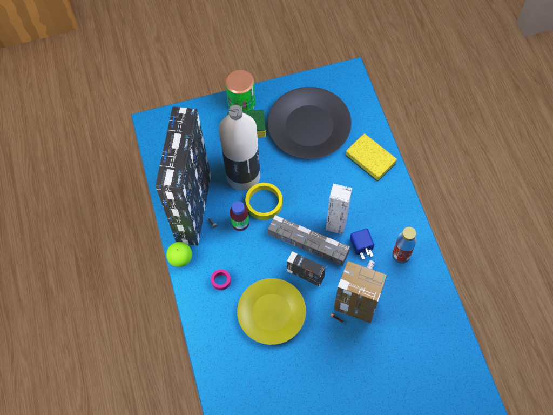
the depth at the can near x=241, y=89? 1.92 m
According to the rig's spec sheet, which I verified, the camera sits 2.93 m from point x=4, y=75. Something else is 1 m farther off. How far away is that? 3.93 m
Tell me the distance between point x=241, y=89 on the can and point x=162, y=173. 0.43 m
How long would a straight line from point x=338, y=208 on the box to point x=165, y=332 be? 0.99 m
